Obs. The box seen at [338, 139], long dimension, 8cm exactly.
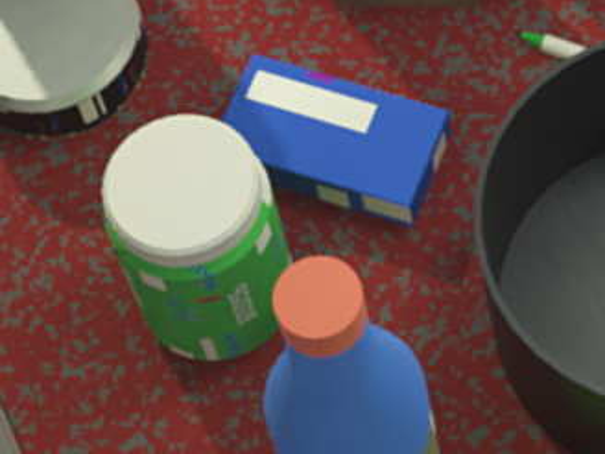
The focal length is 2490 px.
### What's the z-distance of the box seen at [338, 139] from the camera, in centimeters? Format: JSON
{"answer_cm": 90.2}

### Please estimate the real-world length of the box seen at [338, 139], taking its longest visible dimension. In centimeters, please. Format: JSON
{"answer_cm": 8}

